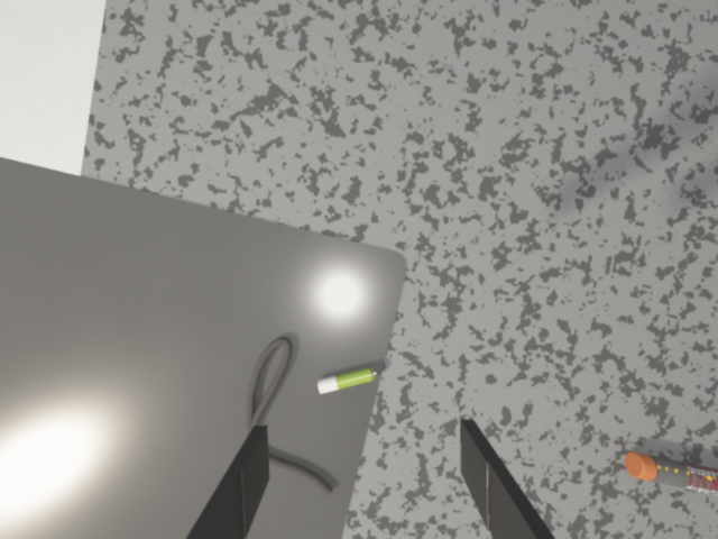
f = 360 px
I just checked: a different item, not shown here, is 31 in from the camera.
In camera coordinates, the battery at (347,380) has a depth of 11 in.
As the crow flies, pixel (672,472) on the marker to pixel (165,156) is 18 in.
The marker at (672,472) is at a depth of 11 in.
